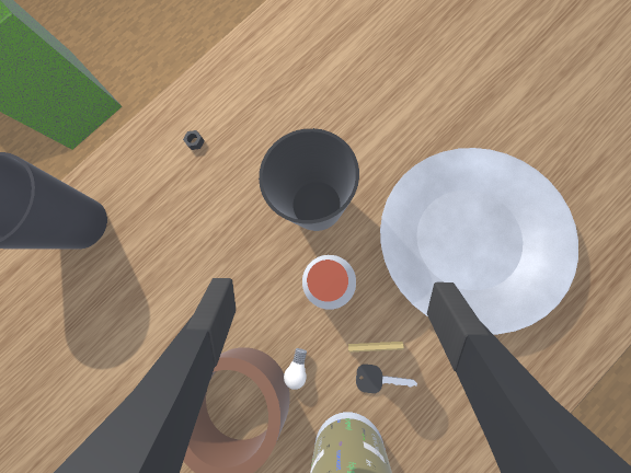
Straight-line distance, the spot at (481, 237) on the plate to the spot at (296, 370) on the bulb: 22.9 centimeters.
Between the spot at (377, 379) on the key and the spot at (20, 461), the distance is 37.7 centimeters.
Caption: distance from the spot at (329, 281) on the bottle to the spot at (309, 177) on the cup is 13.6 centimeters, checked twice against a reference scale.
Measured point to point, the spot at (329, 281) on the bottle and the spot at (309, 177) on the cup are 13.6 centimeters apart.
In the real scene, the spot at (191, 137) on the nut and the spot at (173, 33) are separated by 149 centimeters, point to point.
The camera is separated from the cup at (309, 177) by 30.2 centimeters.
